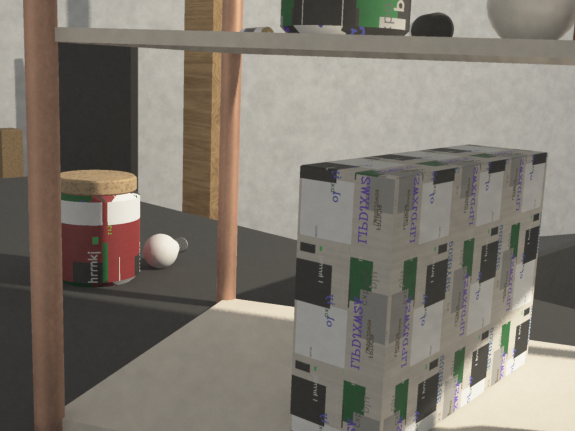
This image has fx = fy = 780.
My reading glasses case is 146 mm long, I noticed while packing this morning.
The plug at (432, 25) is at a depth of 506 mm.
